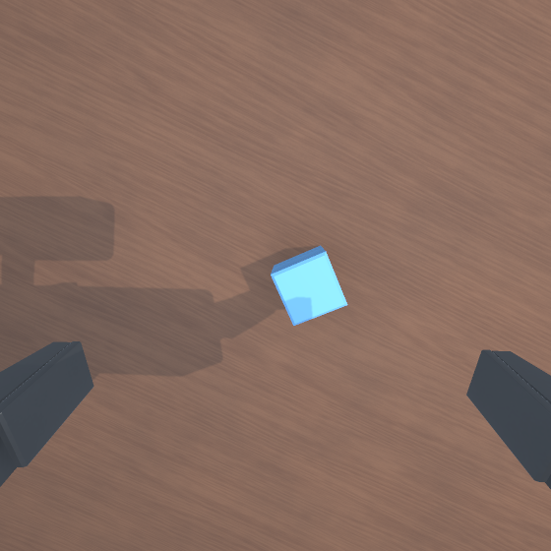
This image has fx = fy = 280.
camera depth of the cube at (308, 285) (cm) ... 13.4
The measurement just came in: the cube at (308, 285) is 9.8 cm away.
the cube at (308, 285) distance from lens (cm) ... 9.8
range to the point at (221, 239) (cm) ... 11.8
